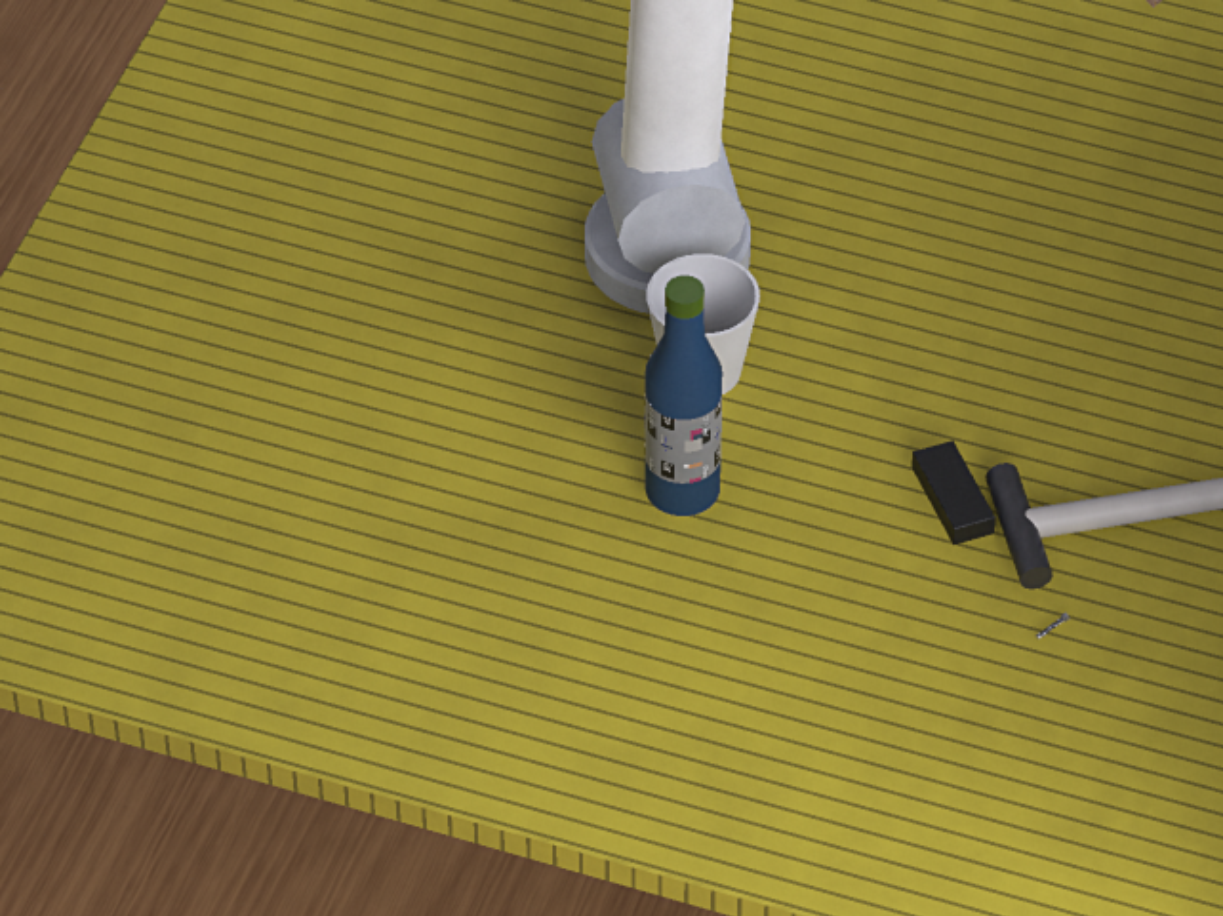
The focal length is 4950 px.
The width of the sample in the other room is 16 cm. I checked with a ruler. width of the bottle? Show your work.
Depth: about 383.2 cm
Edge pixels: (646, 395), (721, 395)
Size in pixels = 721 - 646 = 75 px
True size = depth * size in pixels / focal length = 383.2 * 75 / 4950 = 5.8 cm
